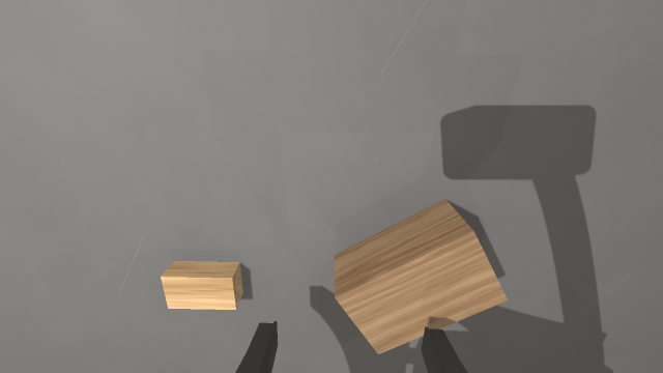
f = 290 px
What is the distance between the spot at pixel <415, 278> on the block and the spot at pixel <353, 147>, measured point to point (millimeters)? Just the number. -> 72
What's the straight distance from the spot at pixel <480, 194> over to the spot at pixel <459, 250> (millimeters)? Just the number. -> 45
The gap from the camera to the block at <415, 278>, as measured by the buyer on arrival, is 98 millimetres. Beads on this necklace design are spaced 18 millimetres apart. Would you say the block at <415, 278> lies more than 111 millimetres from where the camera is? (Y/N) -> N
